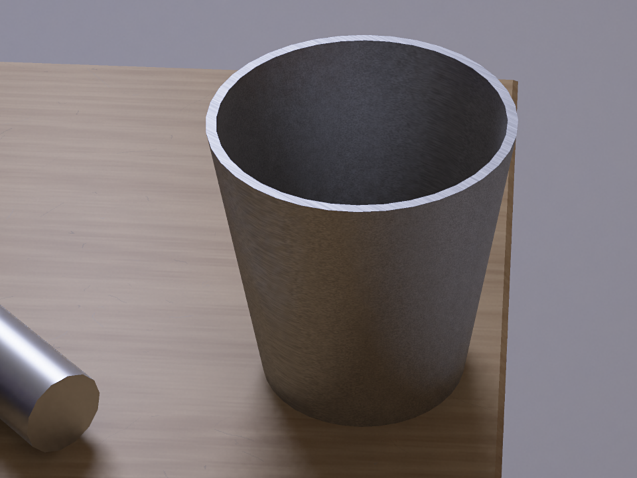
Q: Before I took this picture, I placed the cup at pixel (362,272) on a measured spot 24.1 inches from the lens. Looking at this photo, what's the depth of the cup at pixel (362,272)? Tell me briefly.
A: 24.1 inches from the camera.
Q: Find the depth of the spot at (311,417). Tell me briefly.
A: 26 inches.
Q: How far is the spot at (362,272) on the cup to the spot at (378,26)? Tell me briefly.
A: Straight line: 70.4 inches.
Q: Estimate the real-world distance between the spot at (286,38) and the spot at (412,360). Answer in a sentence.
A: It comes to 68.7 inches.
